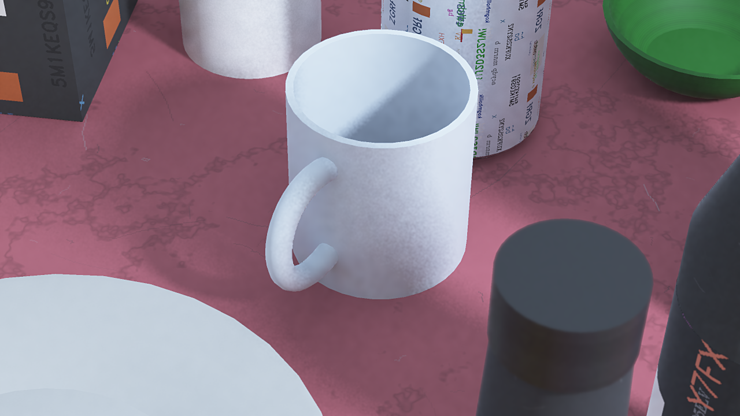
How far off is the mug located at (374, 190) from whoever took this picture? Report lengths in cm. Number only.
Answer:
54.2
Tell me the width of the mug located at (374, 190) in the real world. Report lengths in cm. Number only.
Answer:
7.2
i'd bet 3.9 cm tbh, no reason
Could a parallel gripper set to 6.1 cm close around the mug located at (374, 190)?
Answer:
no
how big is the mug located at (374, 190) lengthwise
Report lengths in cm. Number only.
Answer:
10.9
